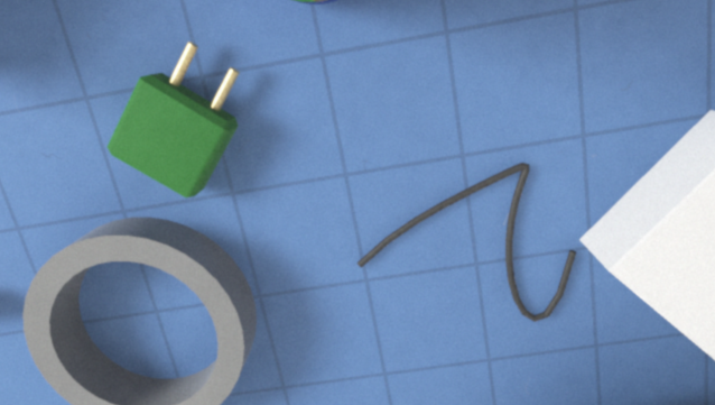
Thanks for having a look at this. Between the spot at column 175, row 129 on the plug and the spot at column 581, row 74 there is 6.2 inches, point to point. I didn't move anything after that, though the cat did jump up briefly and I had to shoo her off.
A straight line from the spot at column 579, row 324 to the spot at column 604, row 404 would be 1.8 inches long.
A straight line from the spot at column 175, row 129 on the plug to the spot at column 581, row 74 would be 6.2 inches long.
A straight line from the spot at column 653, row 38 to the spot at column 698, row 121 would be 1.5 inches long.
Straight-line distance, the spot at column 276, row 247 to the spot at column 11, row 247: 4.6 inches.
